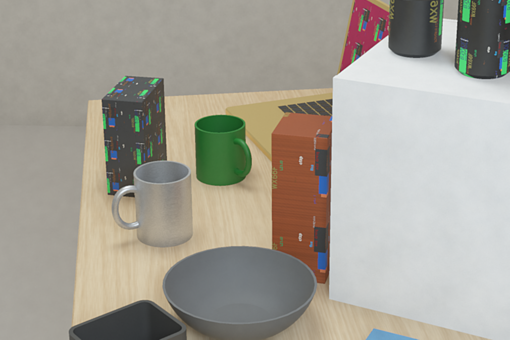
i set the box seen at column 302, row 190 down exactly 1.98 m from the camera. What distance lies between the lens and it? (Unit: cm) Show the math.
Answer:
Distance ≈ 198.0 cm (from the question)
So the depth is 198.0 cm.
